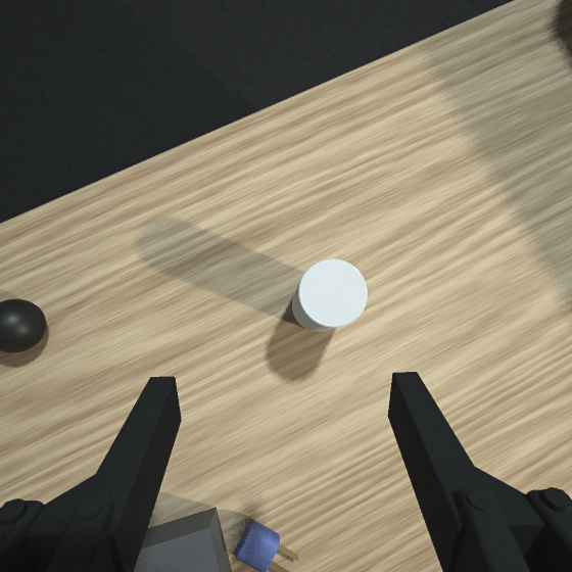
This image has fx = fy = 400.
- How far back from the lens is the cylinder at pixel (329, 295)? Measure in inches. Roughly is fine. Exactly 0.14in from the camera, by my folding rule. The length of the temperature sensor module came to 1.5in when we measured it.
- Roughly 10in. The 0.14in figure must have the wrong number or unit.
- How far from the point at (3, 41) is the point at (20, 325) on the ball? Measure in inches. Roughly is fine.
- approx. 50in
